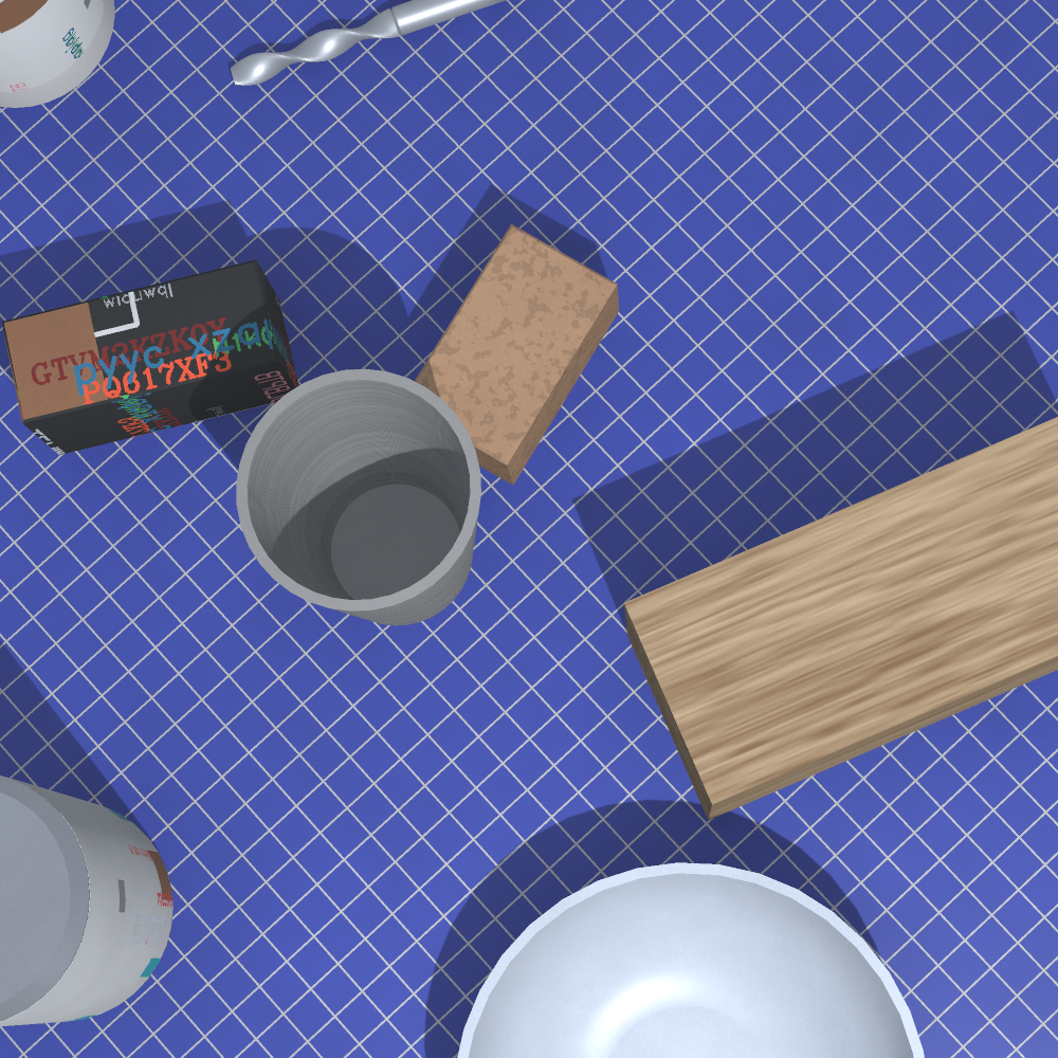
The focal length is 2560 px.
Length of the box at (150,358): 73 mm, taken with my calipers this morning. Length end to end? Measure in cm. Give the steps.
True span = 7.3 cm, as given
So the length is 7.3 cm.
